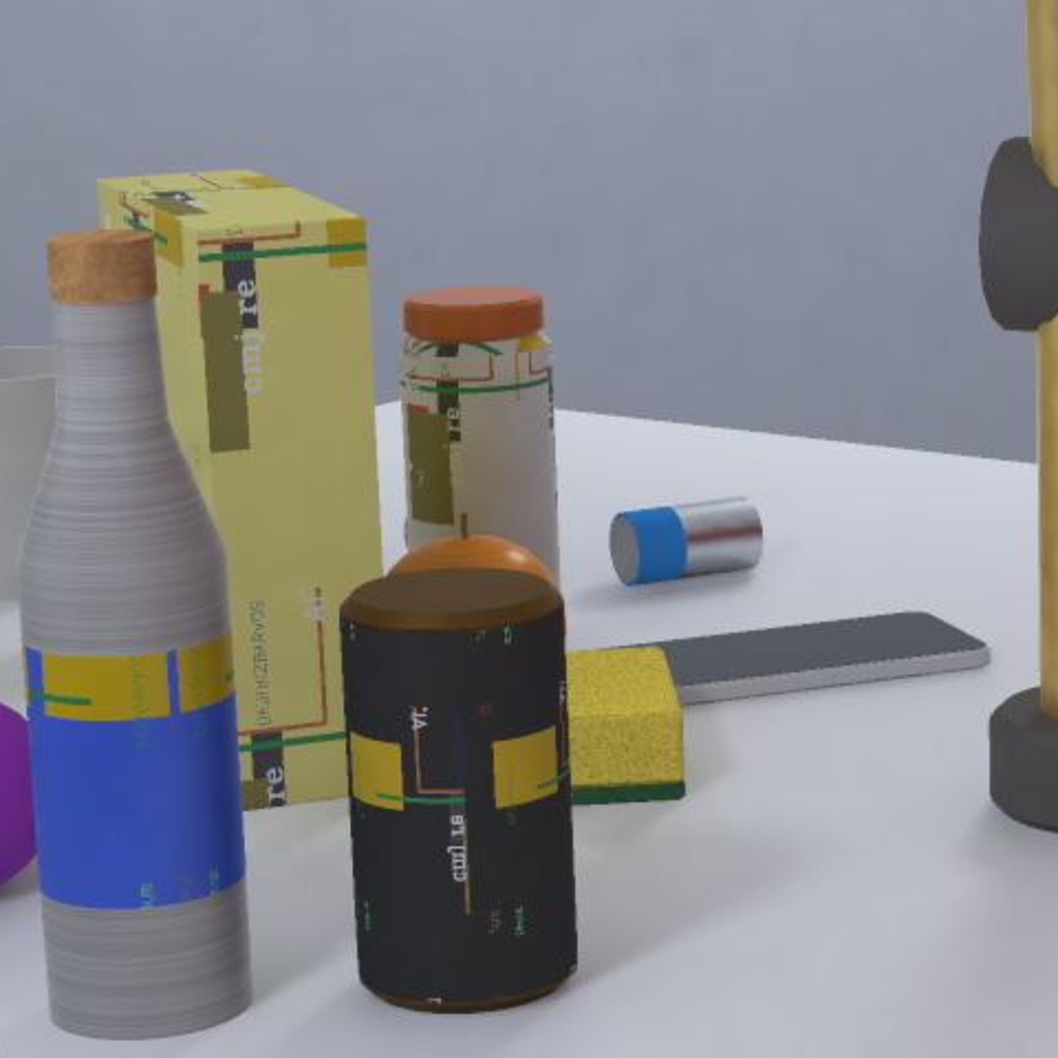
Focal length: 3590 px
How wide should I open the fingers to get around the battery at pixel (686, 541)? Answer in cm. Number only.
3
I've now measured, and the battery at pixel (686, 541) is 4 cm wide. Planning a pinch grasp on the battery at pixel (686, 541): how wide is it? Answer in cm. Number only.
4
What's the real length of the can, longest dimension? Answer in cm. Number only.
17
